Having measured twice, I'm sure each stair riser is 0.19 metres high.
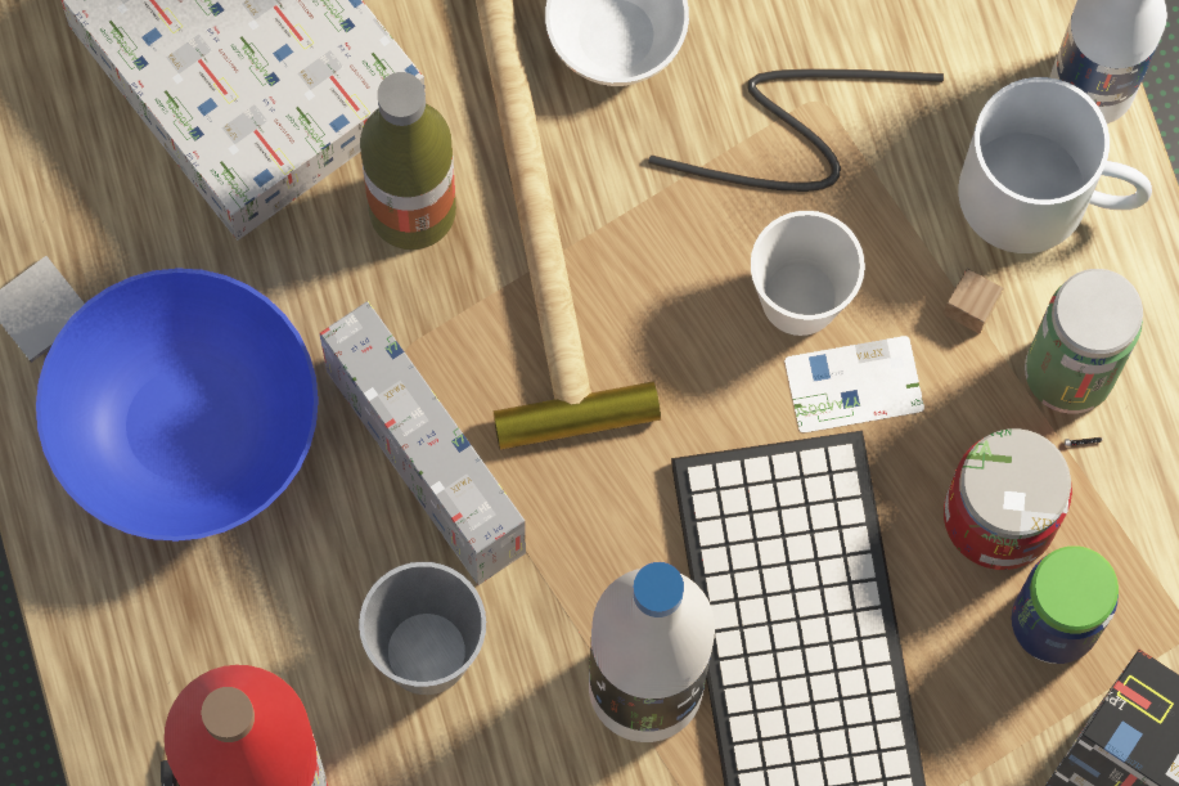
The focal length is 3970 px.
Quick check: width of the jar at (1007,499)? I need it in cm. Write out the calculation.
Distance ≈ 256.6 cm
Edge pixels: (955, 473), (1060, 525)
Apparent span = √((1060 − 955)² + (525 − 473)²) = 117 px
Actual span = distance × apparent span / focal length = 256.6 × 117 / 3970 = 7.6 cm
